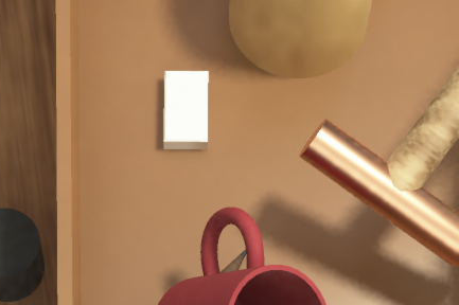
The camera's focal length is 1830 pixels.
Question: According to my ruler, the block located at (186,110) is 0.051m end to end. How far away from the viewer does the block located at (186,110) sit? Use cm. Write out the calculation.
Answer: Real size: about 5.1 cm, as given
Edge pixels: (185, 71), (185, 148)
Apparent size = 148 - 71 = 77 px
Depth = focal length * real size / apparent size = 1830 * 5.1 / 77 = 121.2 cm
